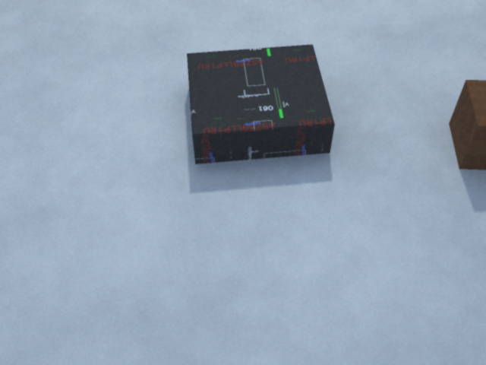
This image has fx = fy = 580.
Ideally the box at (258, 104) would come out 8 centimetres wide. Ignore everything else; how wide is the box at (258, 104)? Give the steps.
Depth ≈ 35.9 cm
Edge pixels: (190, 108), (326, 97)
Size in the image = √((326 − 190)² + (108 − 97)²) = 136 px
Actual size = depth × size in the image ÷ focal length = 35.9 × 136 ÷ 580 = 8.4 cm
